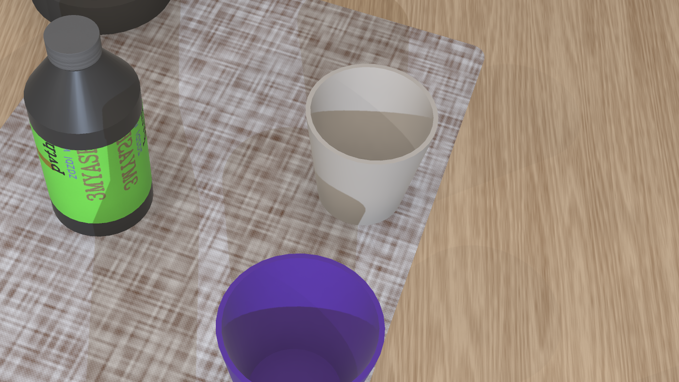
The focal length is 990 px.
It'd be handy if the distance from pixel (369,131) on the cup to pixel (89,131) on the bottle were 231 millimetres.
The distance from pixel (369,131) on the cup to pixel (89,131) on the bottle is 199 millimetres.
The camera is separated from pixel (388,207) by 649 millimetres.
